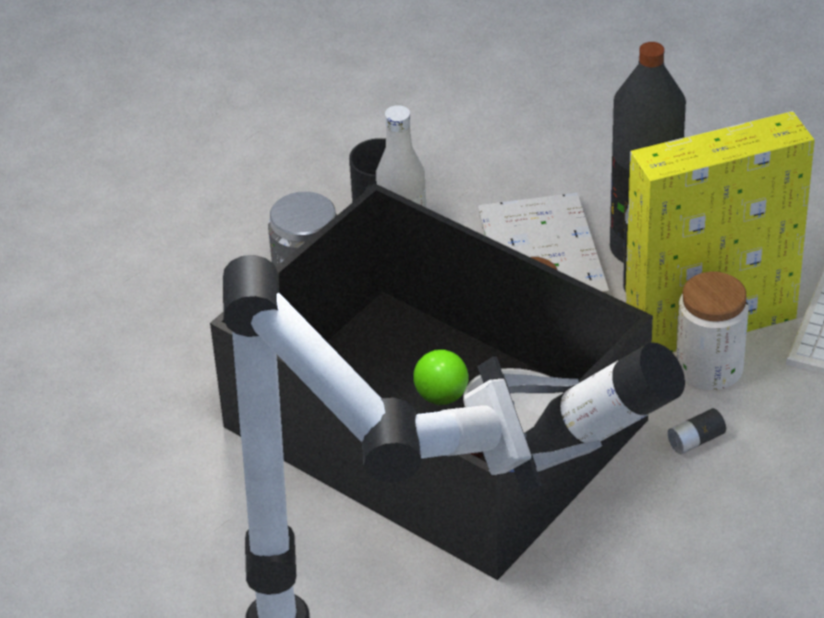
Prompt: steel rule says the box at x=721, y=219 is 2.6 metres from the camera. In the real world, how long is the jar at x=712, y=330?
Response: ~0.14 metres

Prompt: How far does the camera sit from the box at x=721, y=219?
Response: 2.6 metres

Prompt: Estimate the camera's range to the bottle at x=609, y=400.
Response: ~2.17 metres

